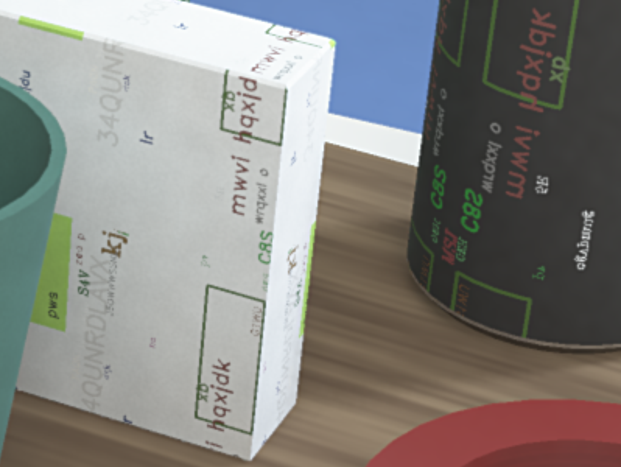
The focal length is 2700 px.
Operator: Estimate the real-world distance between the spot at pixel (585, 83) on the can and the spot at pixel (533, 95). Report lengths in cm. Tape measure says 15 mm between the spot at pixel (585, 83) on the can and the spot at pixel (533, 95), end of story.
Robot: 1.5 cm
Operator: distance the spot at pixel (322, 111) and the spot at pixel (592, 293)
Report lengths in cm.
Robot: about 11.1 cm
